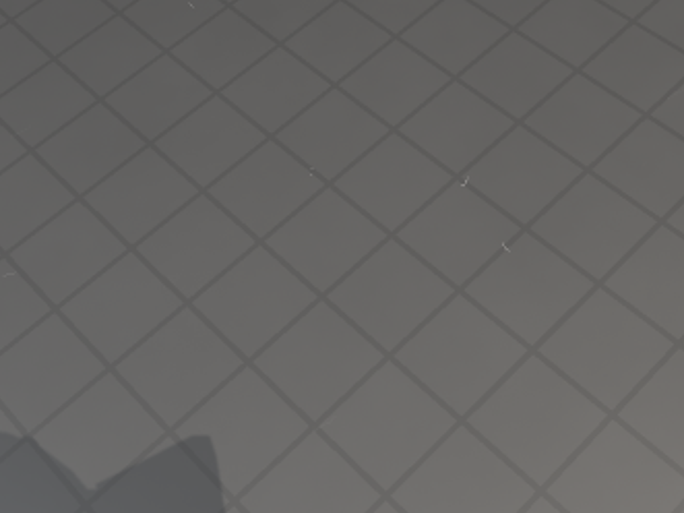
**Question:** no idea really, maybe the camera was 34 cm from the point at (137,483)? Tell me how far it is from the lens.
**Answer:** About 37.2 cm.

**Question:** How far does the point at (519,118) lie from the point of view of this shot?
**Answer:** About 43.5 cm.

